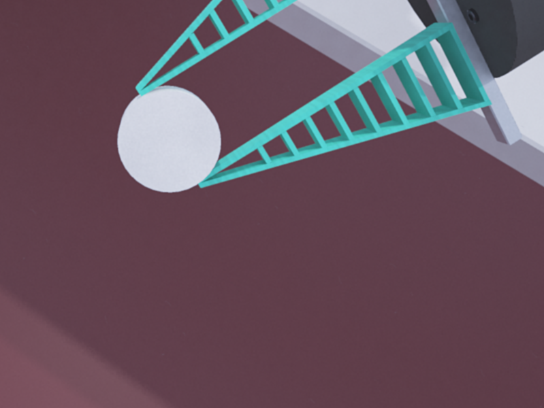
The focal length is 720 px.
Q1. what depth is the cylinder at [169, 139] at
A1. 228 millimeters

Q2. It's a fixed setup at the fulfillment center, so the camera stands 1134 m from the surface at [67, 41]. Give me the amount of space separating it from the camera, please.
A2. About 1134 millimeters, going by the photo. Is 1134 m a typo?

